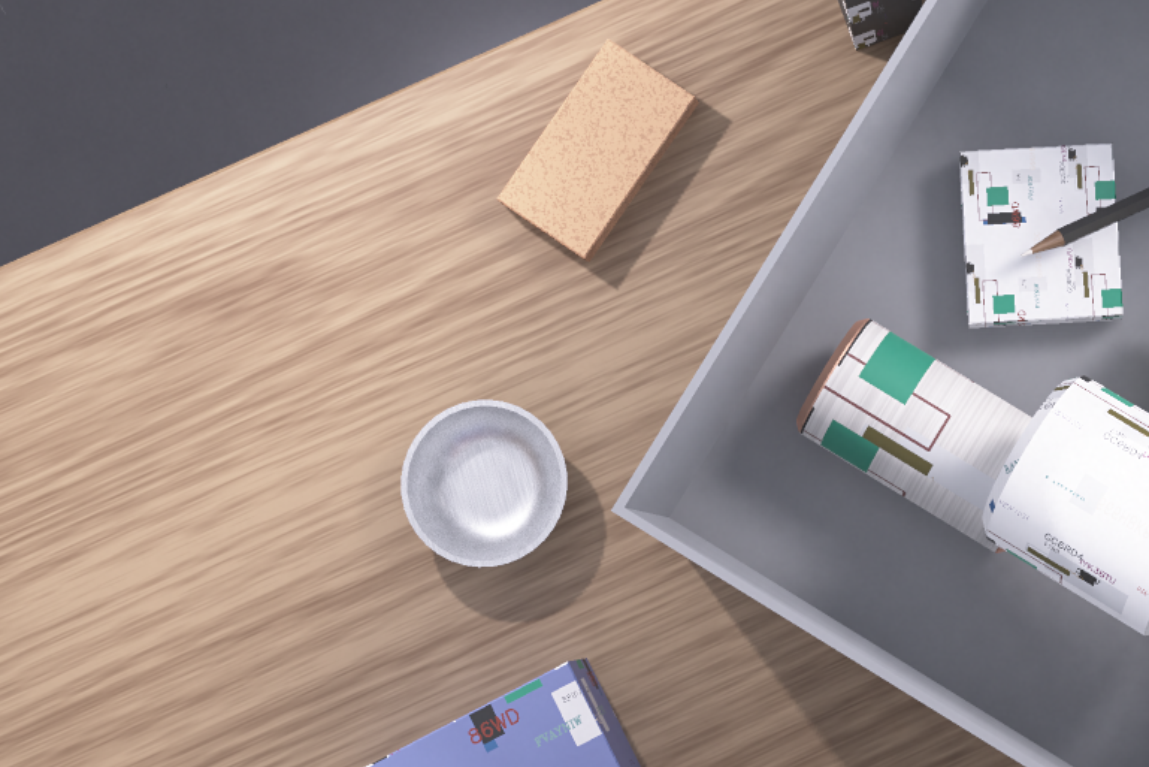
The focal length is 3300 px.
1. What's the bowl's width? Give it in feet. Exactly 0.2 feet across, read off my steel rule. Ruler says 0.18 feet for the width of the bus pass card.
0.2 feet
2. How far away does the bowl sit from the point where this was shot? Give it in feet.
~4.1 feet
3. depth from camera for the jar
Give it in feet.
~3.7 feet
